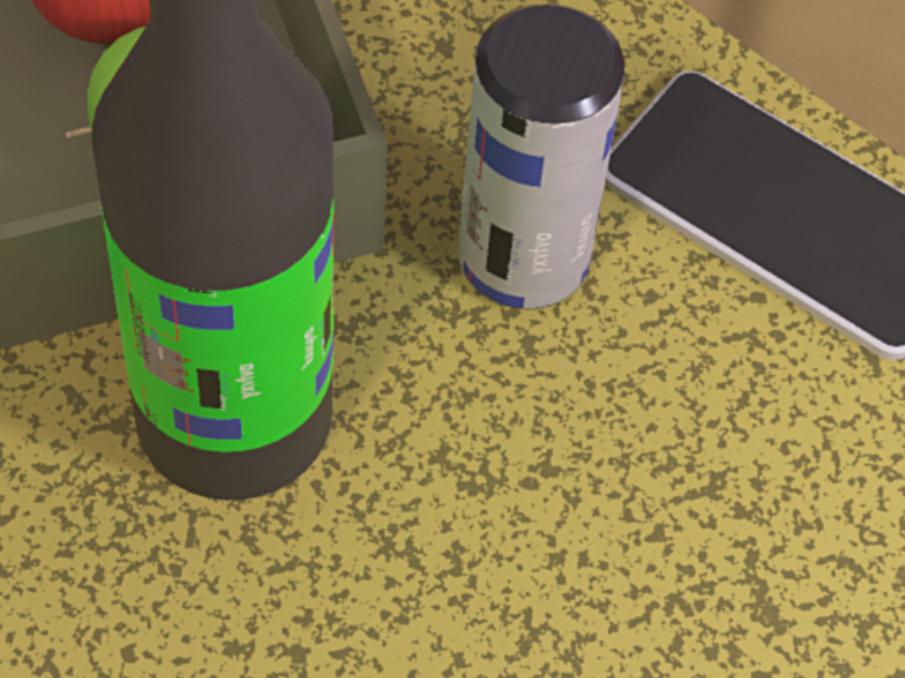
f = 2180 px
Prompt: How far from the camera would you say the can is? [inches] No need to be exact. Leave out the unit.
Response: 30

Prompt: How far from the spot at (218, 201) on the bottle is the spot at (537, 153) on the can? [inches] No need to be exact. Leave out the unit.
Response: 6

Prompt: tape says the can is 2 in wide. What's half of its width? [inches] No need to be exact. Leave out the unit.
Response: 1

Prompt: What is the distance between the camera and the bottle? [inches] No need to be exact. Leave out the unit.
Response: 26

